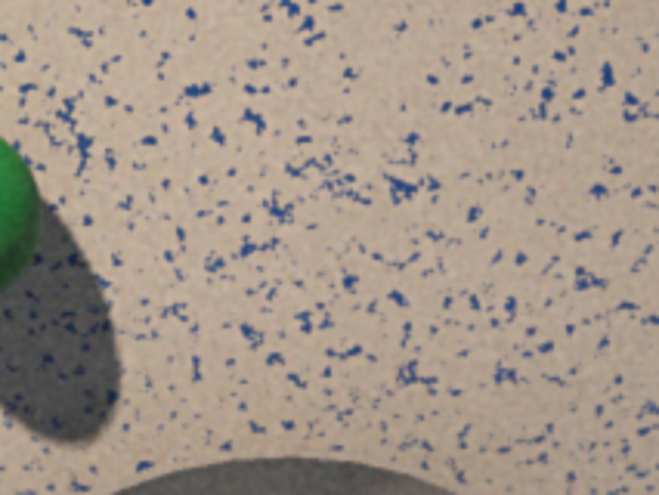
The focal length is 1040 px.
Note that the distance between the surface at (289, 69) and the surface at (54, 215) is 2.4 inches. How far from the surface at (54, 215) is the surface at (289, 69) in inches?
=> 2.4 inches
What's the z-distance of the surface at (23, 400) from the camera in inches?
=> About 9.9 inches
